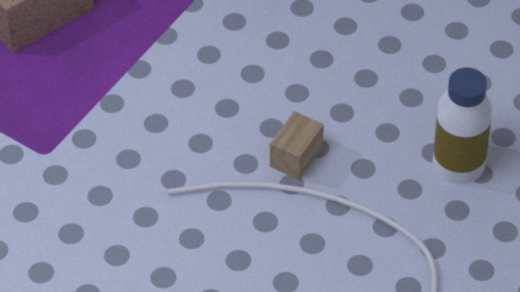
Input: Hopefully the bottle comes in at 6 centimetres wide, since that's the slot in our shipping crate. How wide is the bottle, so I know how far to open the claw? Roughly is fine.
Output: 4 centimetres
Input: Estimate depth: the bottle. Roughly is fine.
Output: 169 centimetres
